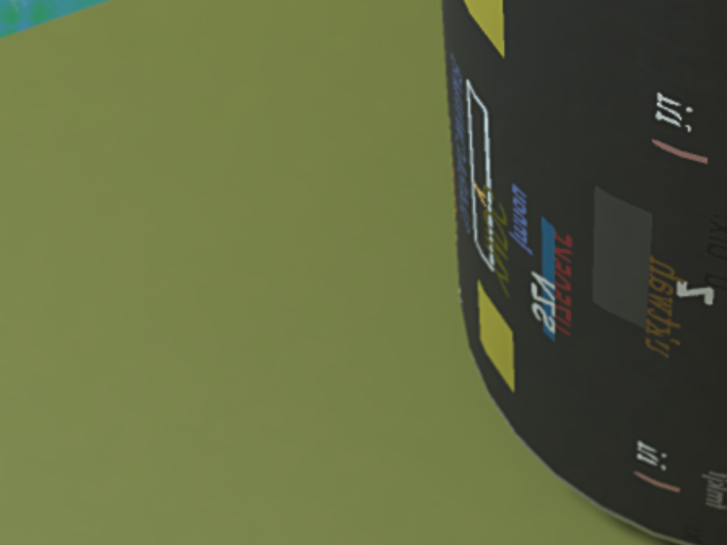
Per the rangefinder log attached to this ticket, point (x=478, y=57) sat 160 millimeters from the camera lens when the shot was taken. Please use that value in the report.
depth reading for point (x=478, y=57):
160 millimeters.
